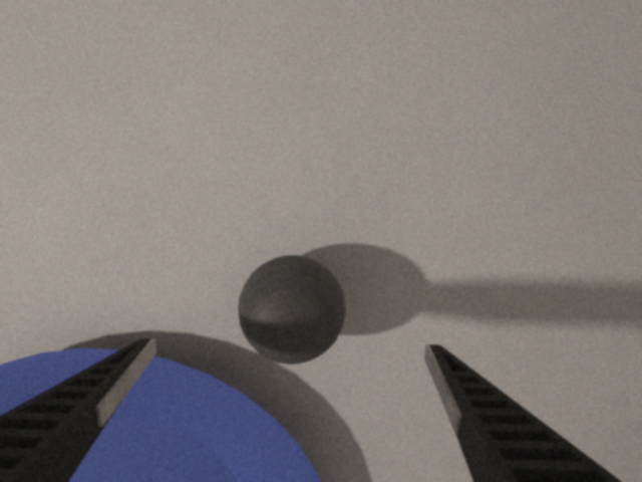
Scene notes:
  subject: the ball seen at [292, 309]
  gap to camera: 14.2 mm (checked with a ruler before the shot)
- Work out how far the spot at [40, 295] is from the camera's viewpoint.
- 18.2 centimeters
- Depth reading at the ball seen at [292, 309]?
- Roughly 14.2 centimeters. The 14.2 mm figure must have the wrong number or unit.
